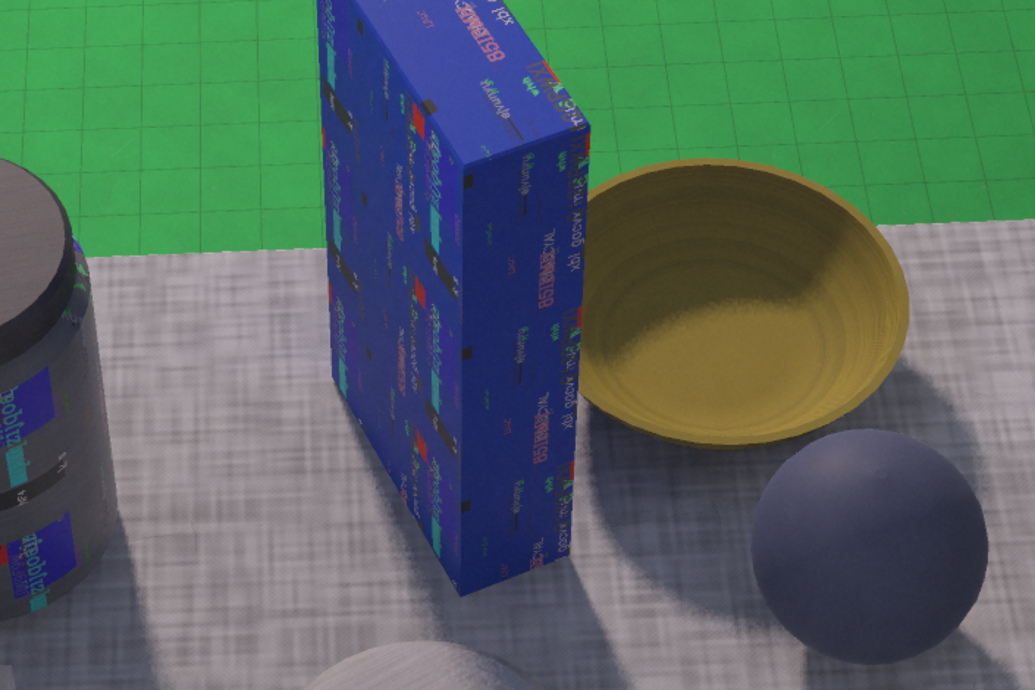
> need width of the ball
roughly 2.6 inches
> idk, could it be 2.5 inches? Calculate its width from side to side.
Somewhere near 2.6 inches.
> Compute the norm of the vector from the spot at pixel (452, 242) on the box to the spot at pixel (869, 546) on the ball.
Estimated: 5.9 inches.
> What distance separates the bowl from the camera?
Roughly 39.5 inches from the viewpoint.
